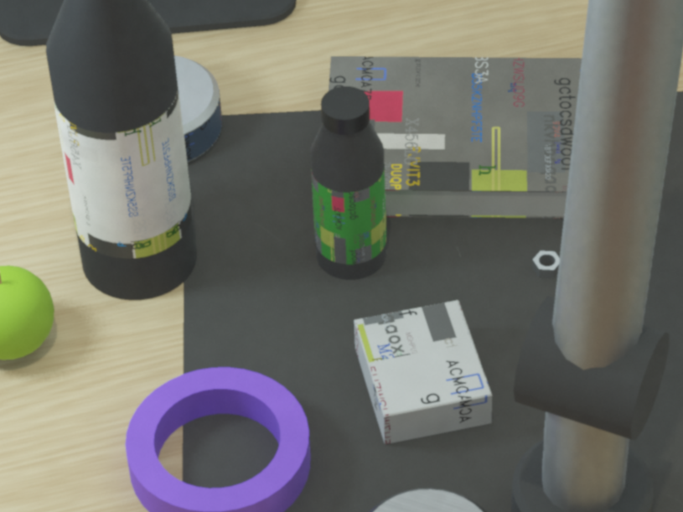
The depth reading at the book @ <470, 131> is 152 centimeters.
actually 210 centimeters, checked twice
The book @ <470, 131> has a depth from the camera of 210 centimeters.
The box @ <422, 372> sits 190 centimeters from the camera.
